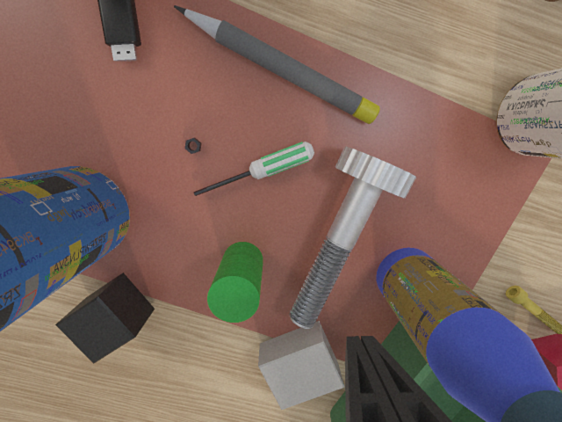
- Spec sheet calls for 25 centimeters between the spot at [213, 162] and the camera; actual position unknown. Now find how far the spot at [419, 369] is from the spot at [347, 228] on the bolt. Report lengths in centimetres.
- 11 centimeters
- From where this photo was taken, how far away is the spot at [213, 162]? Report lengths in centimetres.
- 21.7 centimeters
